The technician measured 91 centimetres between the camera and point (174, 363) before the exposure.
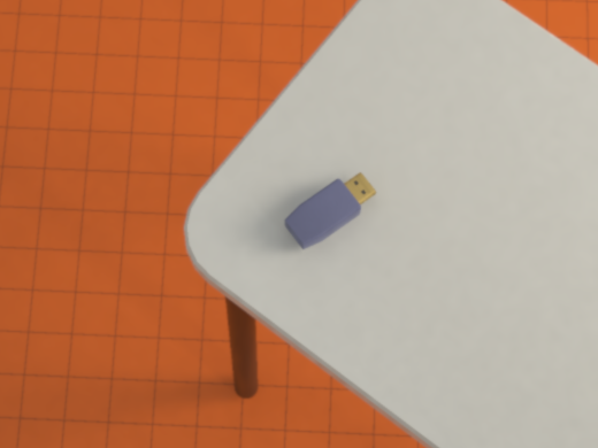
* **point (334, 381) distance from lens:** 90.9 centimetres
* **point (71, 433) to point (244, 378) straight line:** 11.4 centimetres
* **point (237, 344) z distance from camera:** 77.6 centimetres
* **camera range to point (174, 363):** 91 centimetres
